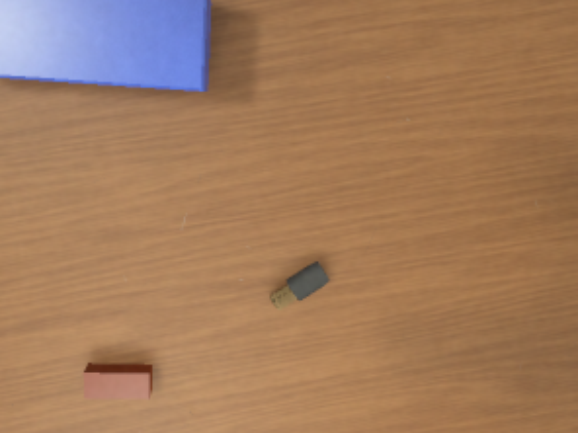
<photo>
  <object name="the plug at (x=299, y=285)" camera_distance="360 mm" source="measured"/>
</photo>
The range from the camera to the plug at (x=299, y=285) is 360 mm.
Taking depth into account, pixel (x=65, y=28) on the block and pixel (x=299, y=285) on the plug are 174 mm apart.
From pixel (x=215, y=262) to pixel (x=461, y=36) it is 177 mm.
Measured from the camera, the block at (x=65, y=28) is 280 mm away.
